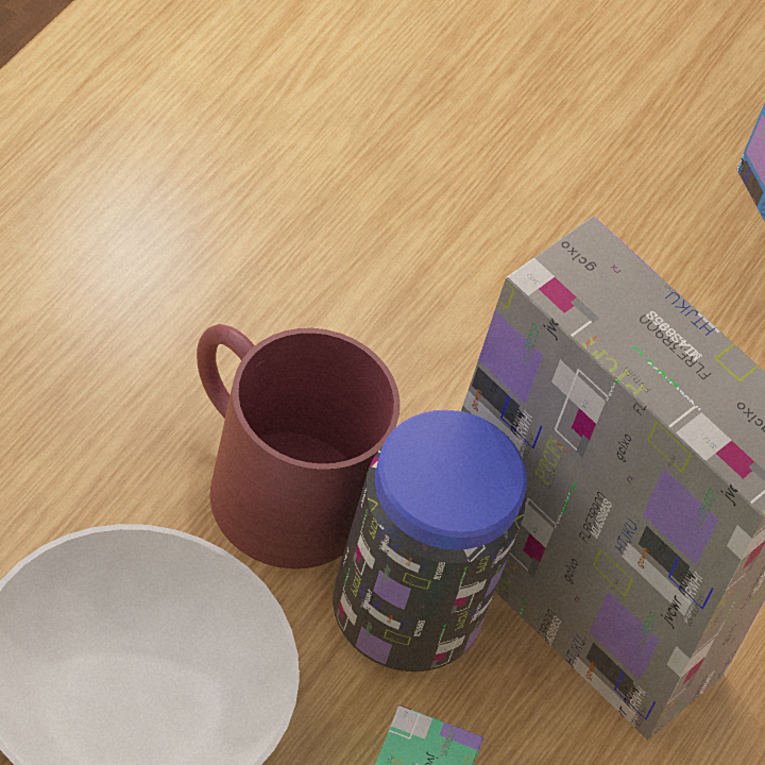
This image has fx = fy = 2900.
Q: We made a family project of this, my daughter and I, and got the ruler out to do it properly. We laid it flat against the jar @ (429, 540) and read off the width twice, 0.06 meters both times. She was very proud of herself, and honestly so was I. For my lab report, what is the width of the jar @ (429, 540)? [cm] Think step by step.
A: Actual size = 6.0 cm (from the question)
Answer: 6.0 cm
